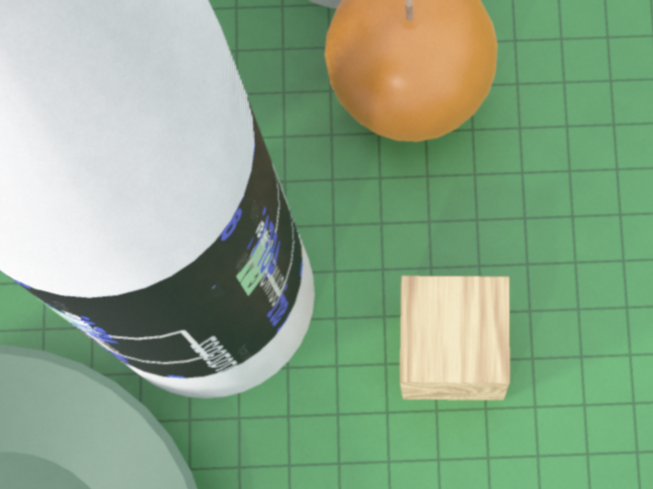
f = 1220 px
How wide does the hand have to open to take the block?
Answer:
approximately 3.5 cm
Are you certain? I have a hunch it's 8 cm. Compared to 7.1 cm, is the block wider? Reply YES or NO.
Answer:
NO
